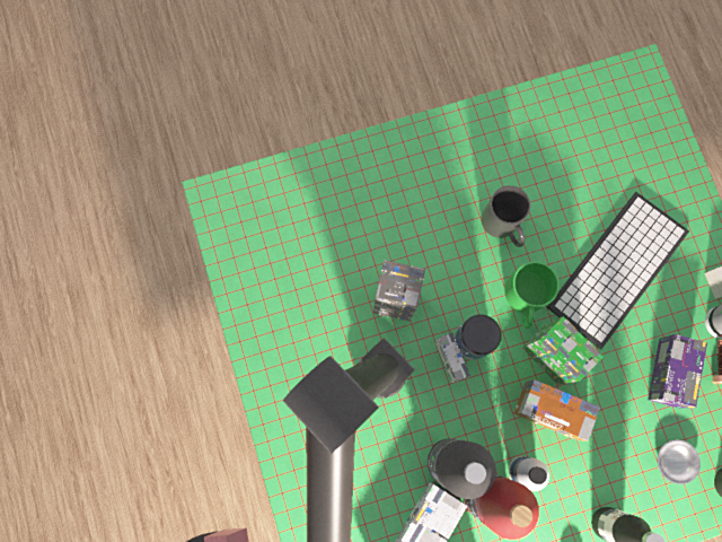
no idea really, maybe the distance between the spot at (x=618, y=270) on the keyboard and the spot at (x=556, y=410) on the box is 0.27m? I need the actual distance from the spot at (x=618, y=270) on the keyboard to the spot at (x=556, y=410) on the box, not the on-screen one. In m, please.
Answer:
0.32m
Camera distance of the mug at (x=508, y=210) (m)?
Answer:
1.5m
